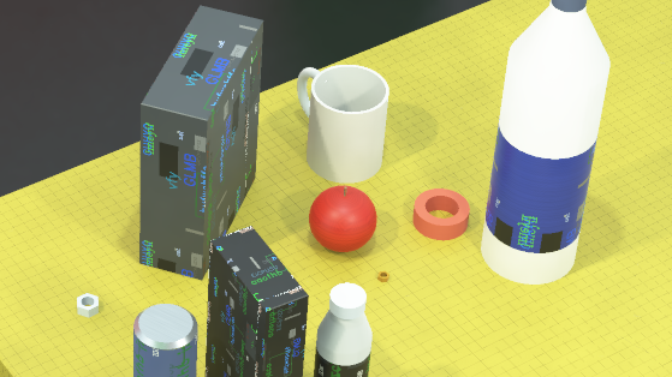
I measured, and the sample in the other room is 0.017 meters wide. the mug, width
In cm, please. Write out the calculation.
Distance ≈ 217.7 cm
Endpoints: (309, 124), (385, 124)
Span in the image = 385 - 309 = 76 px
Focal length ≈ 2270 px
Actual span = distance * span in the image / focal length = 217.7 * 76 / 2270 = 7.3 cm
